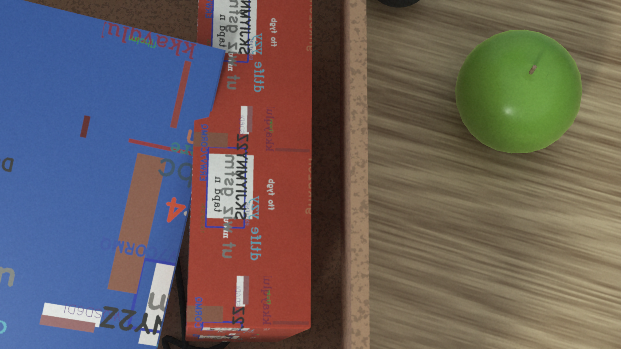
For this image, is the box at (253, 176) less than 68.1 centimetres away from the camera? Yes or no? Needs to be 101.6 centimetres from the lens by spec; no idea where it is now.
Yes.

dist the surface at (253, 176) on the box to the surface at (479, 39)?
Roughly 25.9 centimetres.

